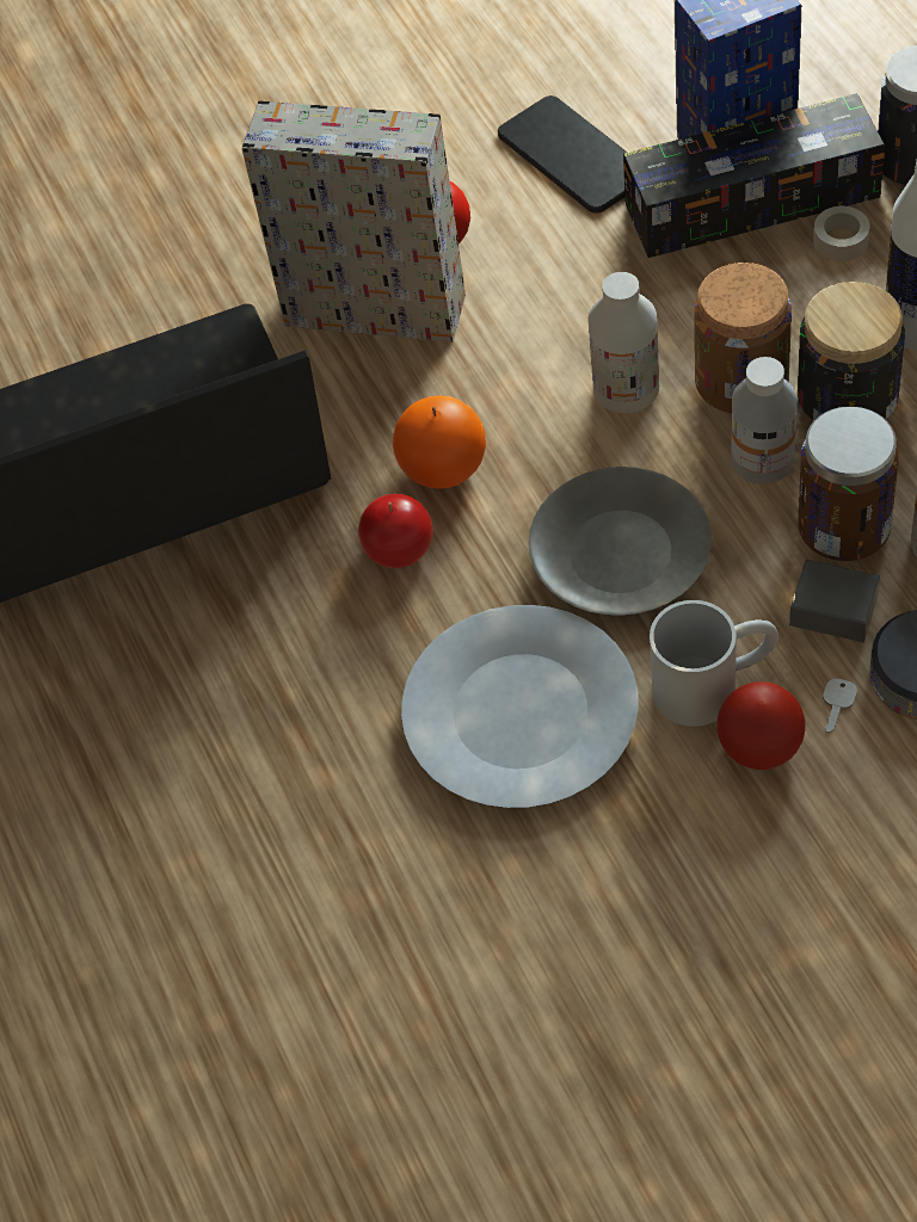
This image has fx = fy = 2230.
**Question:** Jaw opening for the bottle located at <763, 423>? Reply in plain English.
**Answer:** Approximately 0.05 metres.

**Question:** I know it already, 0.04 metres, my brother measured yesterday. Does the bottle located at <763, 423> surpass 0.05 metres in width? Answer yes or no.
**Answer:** No

